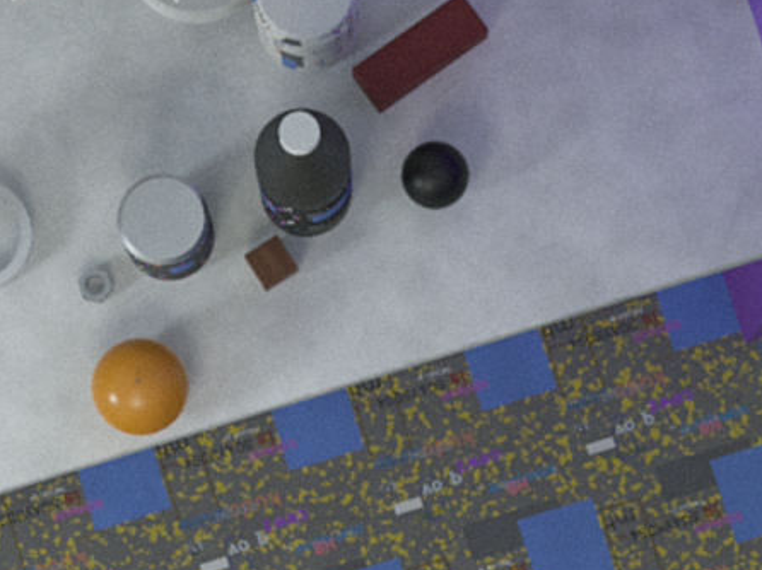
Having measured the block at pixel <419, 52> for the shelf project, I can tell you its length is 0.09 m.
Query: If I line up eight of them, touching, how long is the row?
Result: 0.72 m
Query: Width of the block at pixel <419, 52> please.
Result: 0.03 m
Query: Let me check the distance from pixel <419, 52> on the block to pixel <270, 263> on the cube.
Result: 0.17 m
